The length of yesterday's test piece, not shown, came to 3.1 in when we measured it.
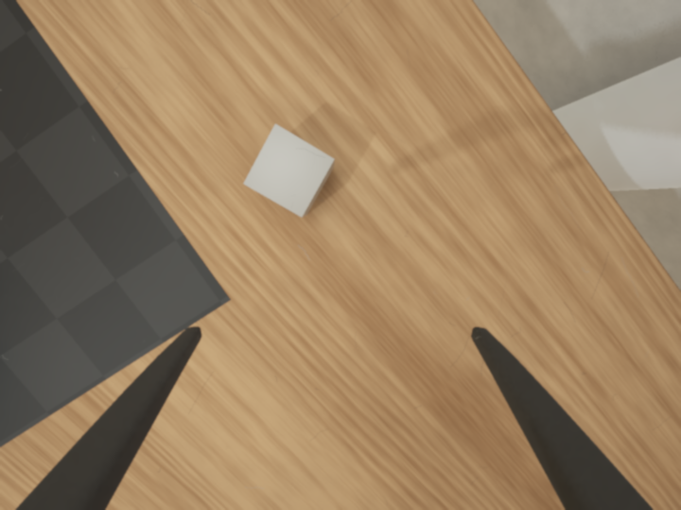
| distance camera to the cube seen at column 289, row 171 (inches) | 6.6 |
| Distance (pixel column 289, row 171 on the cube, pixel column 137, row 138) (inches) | 3.9 |
